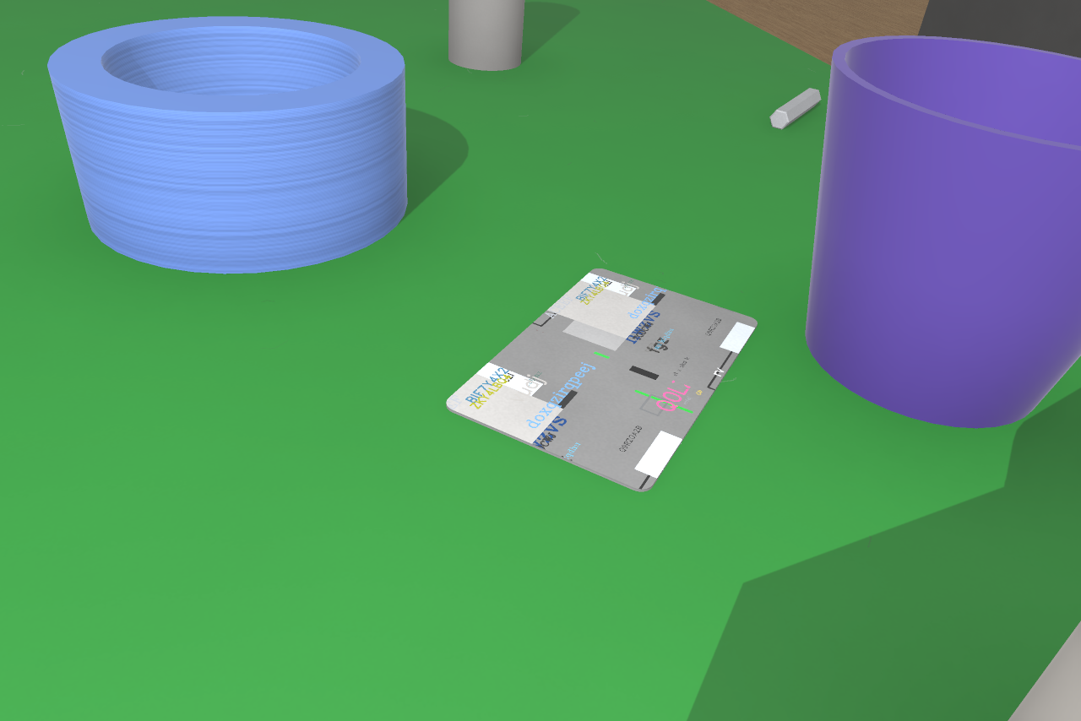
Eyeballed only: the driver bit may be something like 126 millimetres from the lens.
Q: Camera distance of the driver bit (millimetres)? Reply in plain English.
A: Its depth is about 390 millimetres.
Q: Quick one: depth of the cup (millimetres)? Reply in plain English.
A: Its depth is about 172 millimetres.
